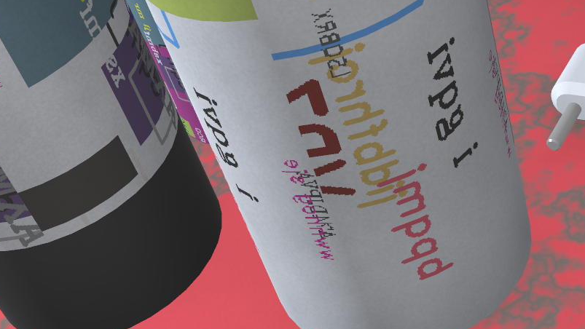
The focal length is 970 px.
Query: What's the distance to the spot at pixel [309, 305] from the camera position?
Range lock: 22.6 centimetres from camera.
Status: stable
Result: 22.6 centimetres
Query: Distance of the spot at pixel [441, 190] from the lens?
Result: Roughly 19.9 centimetres
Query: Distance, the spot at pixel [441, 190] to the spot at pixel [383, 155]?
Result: Roughly 1.8 centimetres
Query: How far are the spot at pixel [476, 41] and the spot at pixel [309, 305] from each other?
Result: Roughly 7.4 centimetres
